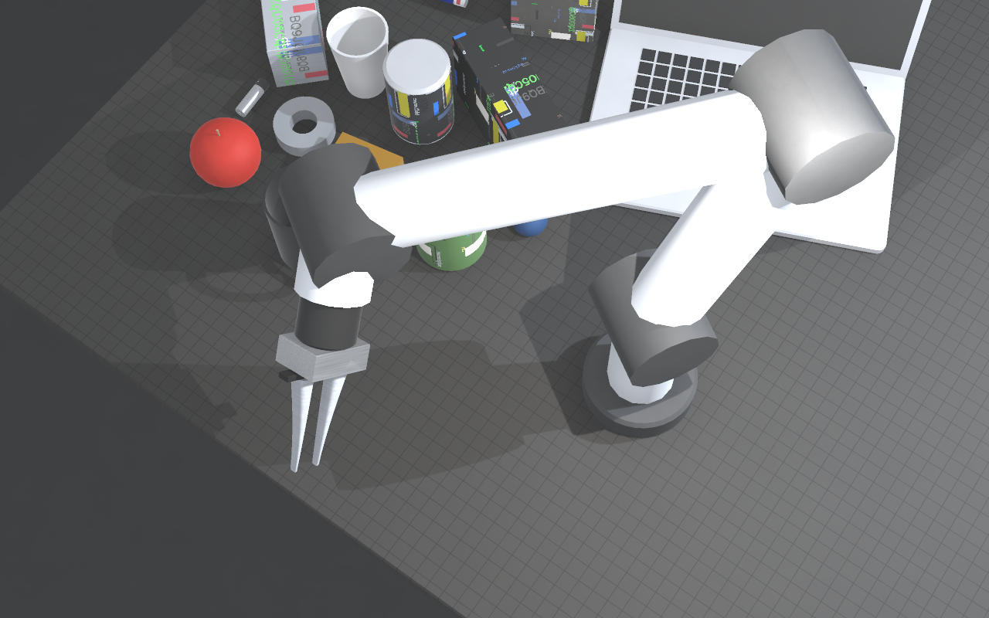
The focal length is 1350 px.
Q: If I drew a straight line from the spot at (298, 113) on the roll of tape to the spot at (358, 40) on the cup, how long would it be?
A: about 0.11 meters
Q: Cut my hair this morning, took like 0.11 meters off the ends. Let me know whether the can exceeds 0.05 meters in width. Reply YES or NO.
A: YES
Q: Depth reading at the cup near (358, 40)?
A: about 1.56 meters
